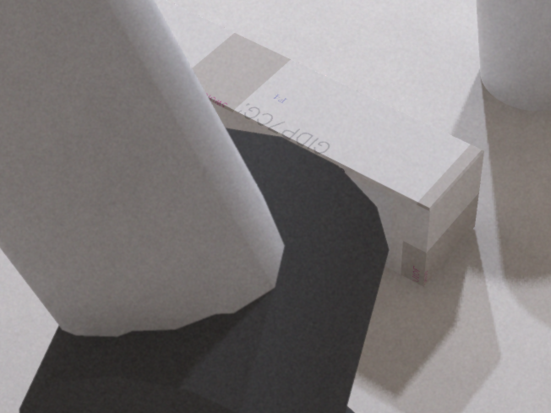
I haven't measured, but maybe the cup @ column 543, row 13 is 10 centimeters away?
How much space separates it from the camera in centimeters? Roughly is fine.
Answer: 53
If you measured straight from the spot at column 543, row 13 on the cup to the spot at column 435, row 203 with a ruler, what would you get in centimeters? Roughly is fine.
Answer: 10
